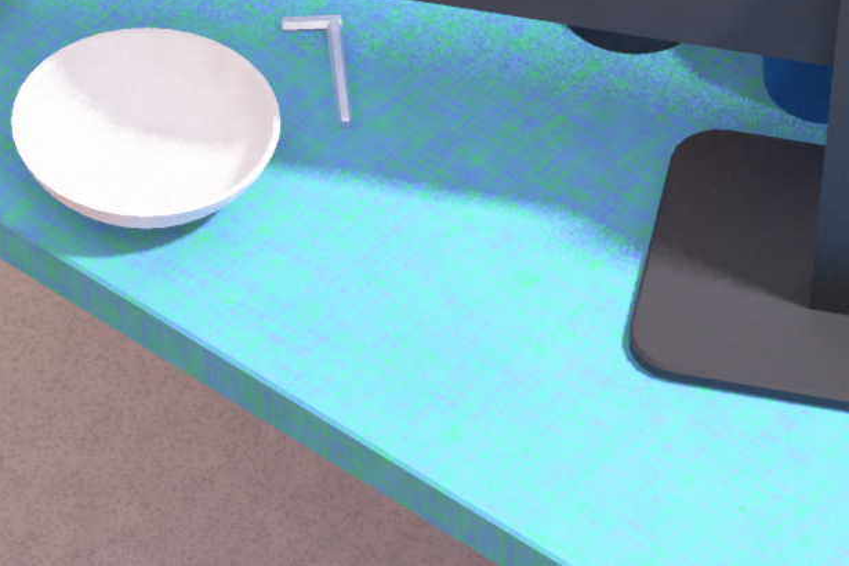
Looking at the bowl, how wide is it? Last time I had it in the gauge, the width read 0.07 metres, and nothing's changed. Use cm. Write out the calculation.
Real size ≈ 7.0 cm (from the question)
No estimate is needed, so the answer is 7.0 cm.
